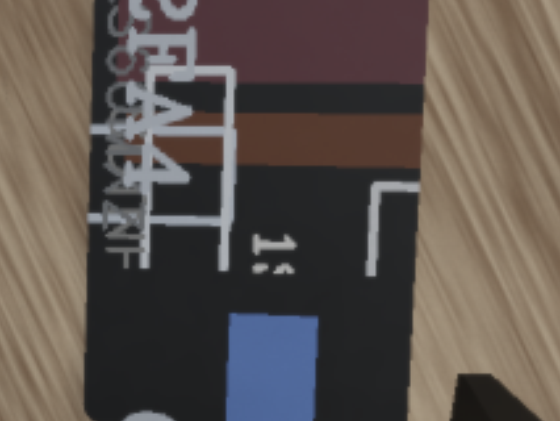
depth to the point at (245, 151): 0.173 m
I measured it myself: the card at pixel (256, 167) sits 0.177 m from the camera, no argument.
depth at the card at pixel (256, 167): 0.177 m
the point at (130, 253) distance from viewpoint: 0.177 m
